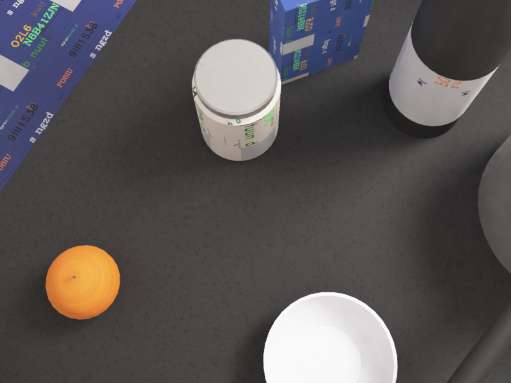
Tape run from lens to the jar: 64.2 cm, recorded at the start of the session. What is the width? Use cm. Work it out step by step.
Distance ~ 64.2 cm (your figure)
Edges: (194, 99), (280, 99)
Span in pixels = 280 - 194 = 86 px
Focal length ~ 680 px
Actual span = distance * span in pixels / focal length = 64.2 * 86 / 680 = 8.1 cm
